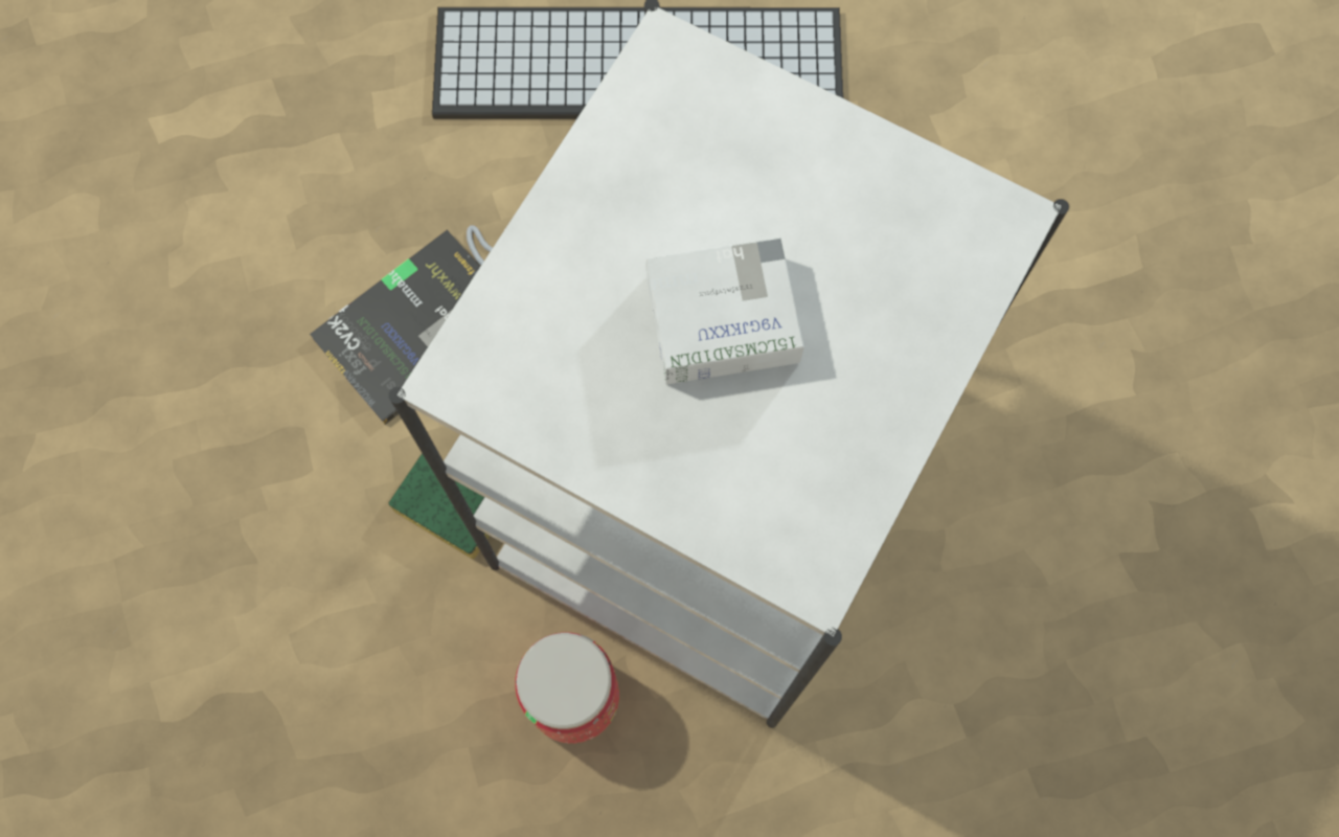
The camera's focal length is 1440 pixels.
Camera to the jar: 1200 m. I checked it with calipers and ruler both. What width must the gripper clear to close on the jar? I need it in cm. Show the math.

1200 m can't be right, so I'll go by the picture.
Depth ≈ 122.5 cm
Opposite edges: (519, 704), (614, 672)
Apparent size = √((614 − 519)² + (704 − 672)²) = 100 px
True size = depth × apparent size ÷ focal length = 122.5 × 100 ÷ 1440 = 8.5 cm
